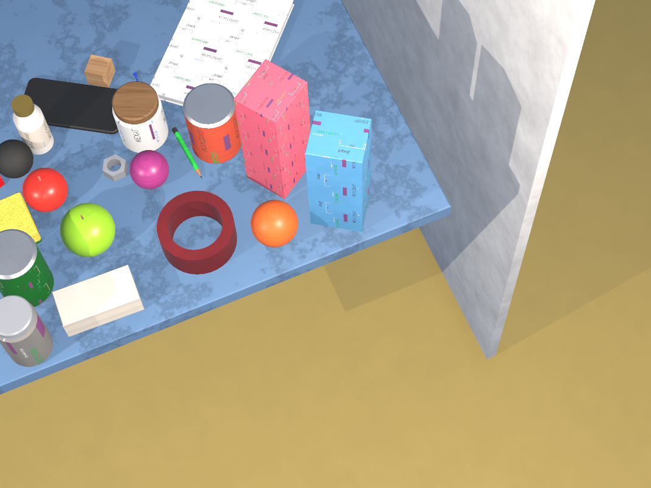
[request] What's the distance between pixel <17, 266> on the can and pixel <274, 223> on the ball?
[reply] About 0.35 metres.
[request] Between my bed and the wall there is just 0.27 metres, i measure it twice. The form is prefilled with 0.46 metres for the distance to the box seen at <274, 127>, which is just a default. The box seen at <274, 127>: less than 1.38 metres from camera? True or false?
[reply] False.
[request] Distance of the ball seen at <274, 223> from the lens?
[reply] About 1.73 metres.
